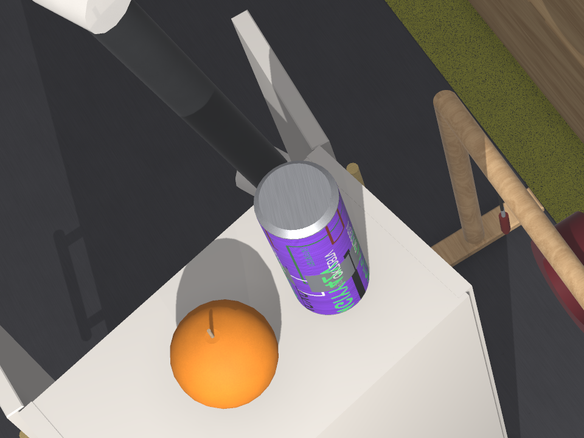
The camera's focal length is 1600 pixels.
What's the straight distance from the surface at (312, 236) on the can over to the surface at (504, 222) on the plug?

About 0.599 m.

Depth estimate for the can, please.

About 0.966 m.

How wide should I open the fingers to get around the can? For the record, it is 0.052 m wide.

0.052 m.

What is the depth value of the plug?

About 1.543 m.

